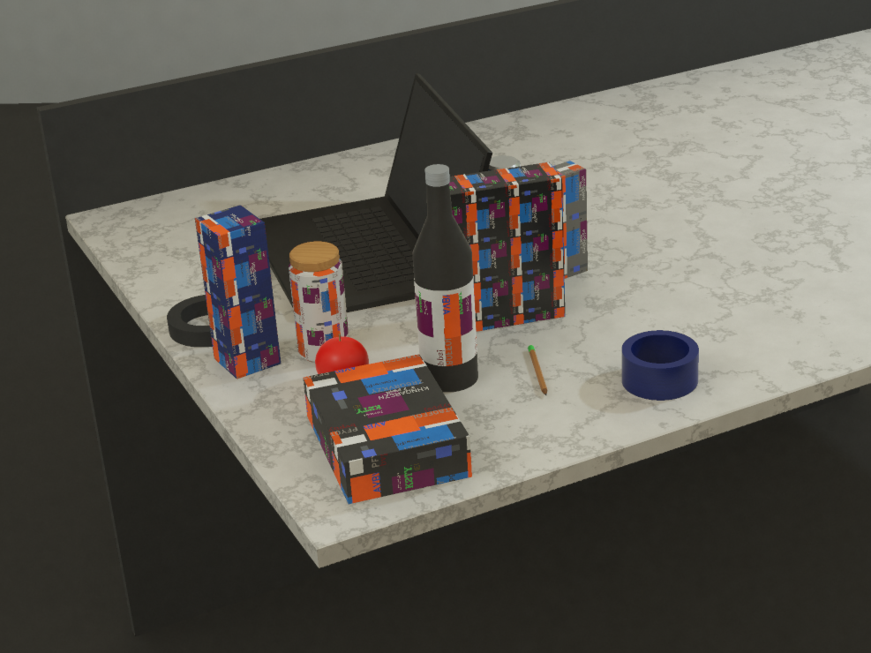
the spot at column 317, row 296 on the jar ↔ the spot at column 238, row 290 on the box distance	0.1 m.
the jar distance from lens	2.28 m.
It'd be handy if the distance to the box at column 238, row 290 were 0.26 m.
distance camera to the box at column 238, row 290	2.26 m.
